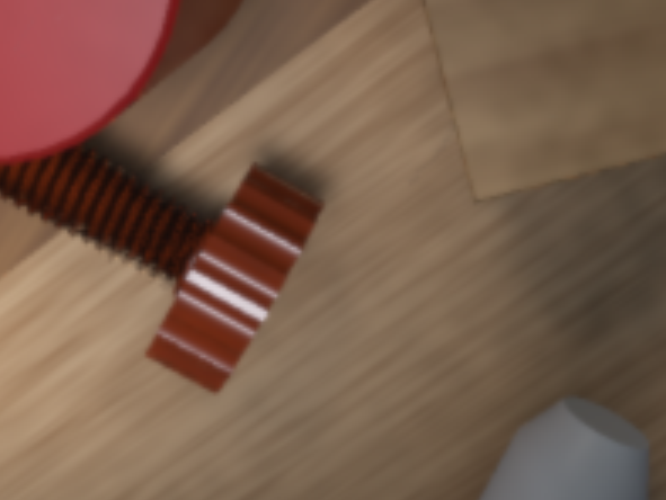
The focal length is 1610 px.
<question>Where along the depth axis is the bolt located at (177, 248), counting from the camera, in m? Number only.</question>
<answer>0.207</answer>
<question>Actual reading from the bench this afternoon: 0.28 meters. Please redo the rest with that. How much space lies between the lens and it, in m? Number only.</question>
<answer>0.28</answer>
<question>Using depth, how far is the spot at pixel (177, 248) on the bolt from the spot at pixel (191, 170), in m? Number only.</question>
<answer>0.027</answer>
